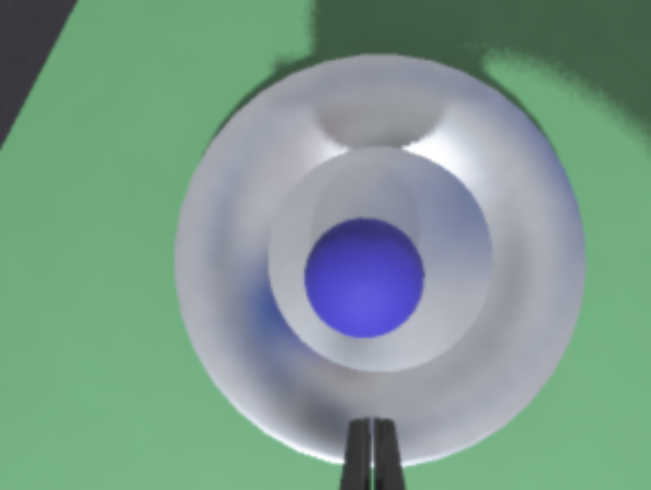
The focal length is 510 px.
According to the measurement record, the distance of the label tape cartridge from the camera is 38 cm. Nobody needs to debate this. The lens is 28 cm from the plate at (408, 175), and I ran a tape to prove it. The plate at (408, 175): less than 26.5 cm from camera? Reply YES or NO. NO.
